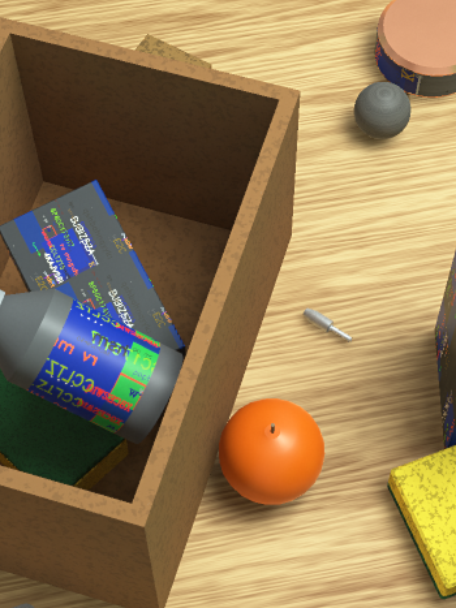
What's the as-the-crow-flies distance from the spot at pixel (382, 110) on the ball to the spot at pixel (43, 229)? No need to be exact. approx. 29 centimetres
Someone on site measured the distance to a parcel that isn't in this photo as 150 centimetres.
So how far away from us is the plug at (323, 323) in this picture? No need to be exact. approx. 96 centimetres
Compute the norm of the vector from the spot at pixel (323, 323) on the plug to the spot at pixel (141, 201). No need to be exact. approx. 17 centimetres
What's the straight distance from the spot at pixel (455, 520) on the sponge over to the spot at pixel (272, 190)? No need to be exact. approx. 24 centimetres
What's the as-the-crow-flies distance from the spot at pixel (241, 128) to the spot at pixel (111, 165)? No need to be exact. approx. 13 centimetres
